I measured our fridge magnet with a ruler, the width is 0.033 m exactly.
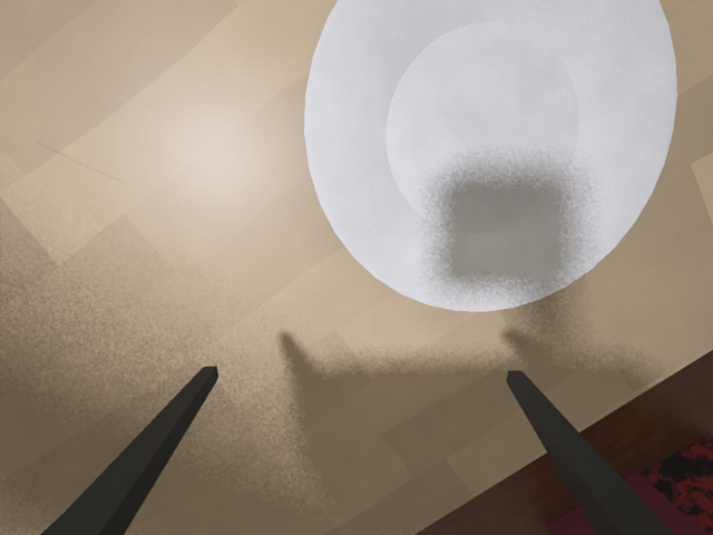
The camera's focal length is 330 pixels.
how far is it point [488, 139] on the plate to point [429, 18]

About 0.056 m

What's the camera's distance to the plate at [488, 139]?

About 0.156 m

